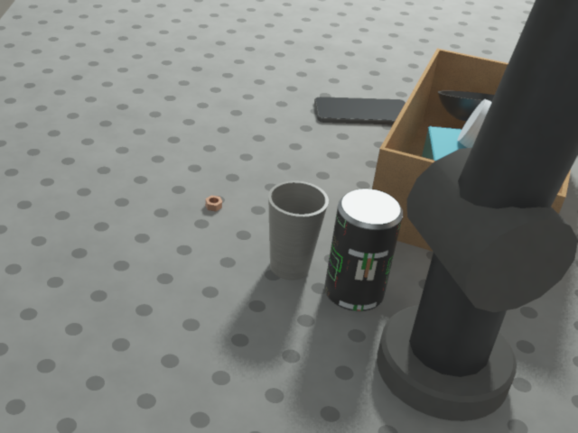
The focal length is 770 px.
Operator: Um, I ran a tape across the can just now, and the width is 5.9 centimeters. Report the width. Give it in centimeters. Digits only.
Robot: 5.9
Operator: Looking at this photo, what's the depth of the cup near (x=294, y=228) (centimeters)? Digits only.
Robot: 76.9
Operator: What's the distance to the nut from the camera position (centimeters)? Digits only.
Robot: 91
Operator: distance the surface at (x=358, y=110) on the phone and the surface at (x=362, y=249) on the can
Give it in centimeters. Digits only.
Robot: 41.5
